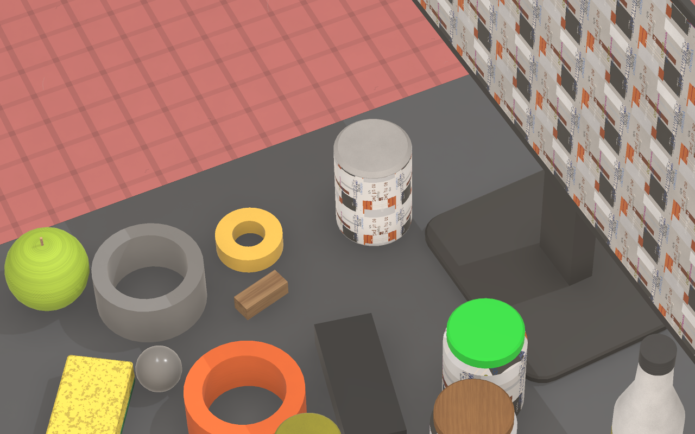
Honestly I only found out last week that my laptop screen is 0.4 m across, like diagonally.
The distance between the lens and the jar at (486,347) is 2.1 m.
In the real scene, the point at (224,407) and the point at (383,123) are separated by 0.3 m, point to point.
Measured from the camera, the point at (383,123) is 2.2 m away.
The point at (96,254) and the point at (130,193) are 0.9 m apart.
